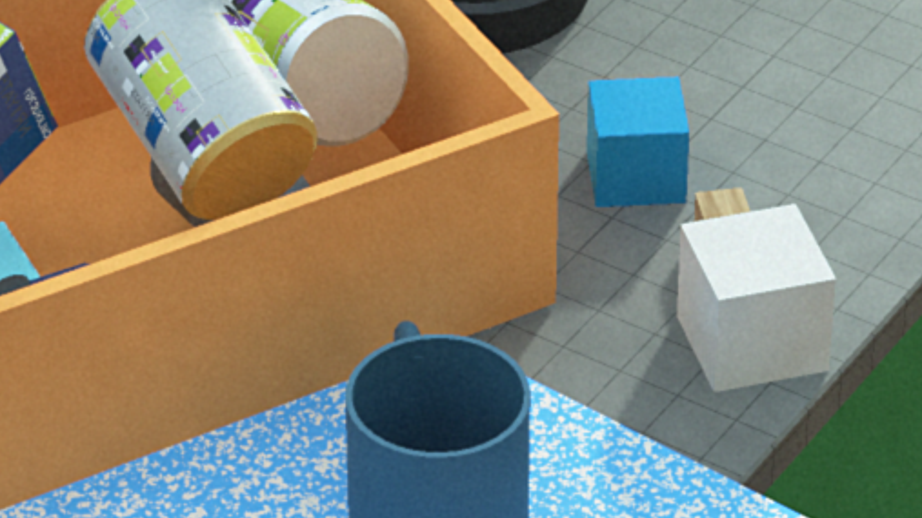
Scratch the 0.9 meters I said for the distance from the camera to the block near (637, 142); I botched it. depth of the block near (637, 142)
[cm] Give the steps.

Real span ≈ 5.1 cm
Edge pixels: (587, 144), (687, 139)
Apparent span = √((687 − 587)² + (144 − 139)²) = 100 px
Focal length ≈ 4190 px
Depth = focal length × real span / apparent span = 4190 × 5.1 / 100 = 213.7 cm
